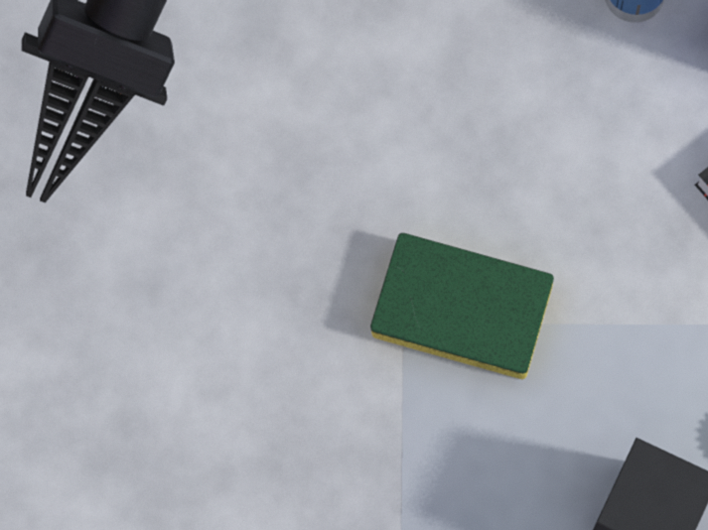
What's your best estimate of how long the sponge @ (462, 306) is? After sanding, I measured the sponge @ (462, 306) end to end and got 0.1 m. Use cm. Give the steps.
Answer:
Physical size ≈ 10.0 cm, as given
Answer: 10.0 cm
